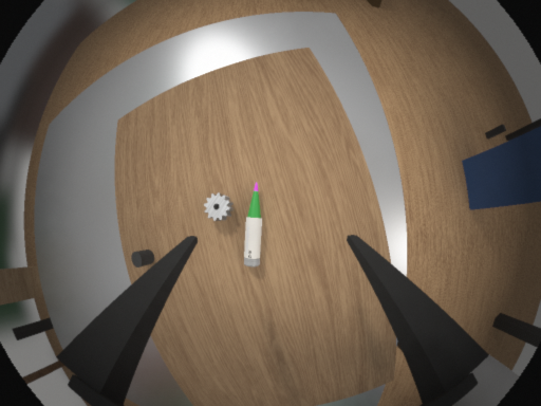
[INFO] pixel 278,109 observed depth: 22 centimetres
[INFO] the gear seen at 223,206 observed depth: 20 centimetres
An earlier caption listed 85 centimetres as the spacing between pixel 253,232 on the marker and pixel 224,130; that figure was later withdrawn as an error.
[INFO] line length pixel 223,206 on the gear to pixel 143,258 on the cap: 13 centimetres
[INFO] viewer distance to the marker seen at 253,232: 19 centimetres
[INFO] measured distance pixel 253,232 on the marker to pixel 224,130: 13 centimetres
